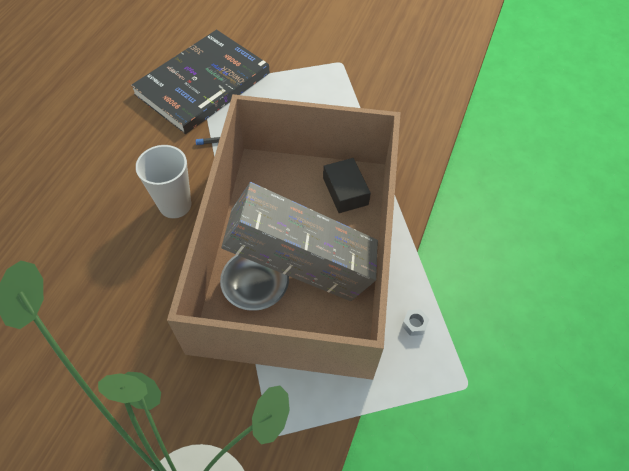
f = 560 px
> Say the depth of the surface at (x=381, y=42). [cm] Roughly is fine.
112 centimetres
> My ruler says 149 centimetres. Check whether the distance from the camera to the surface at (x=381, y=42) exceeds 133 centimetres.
yes
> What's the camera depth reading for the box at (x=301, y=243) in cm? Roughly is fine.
97 centimetres
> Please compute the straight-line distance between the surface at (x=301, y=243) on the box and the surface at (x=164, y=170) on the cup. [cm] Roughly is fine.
37 centimetres
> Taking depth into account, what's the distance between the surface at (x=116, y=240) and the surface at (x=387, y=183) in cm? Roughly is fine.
57 centimetres
